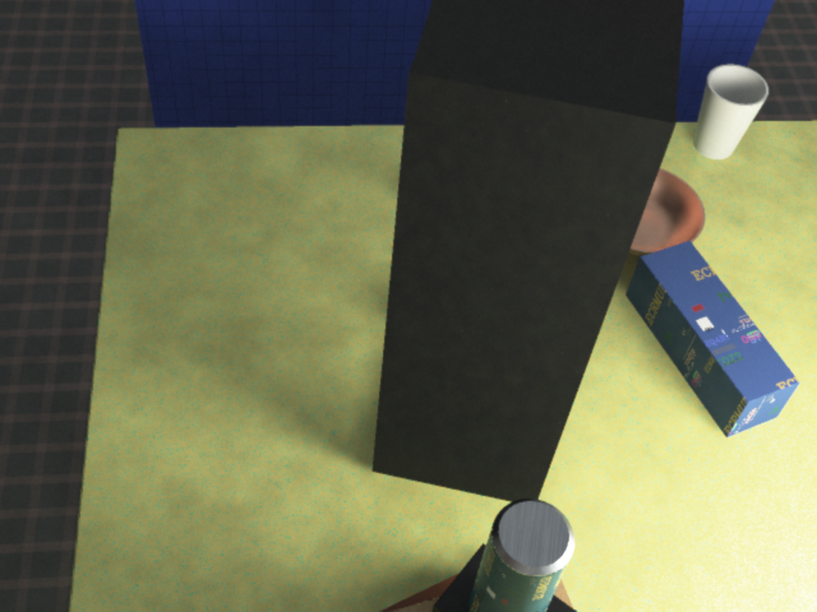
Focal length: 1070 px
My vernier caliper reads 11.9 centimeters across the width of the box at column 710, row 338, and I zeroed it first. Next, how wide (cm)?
11.9 centimeters

